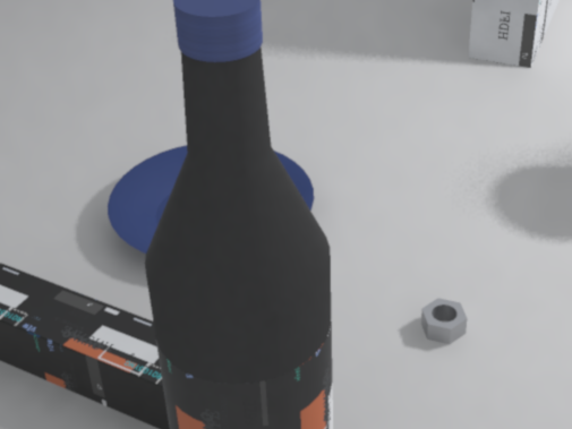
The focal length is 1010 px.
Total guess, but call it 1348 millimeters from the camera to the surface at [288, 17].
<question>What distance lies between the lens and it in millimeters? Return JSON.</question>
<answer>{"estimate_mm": 1005}</answer>
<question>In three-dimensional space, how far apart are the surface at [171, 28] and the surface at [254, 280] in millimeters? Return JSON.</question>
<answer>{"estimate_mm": 649}</answer>
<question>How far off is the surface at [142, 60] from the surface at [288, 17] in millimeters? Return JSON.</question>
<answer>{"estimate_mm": 158}</answer>
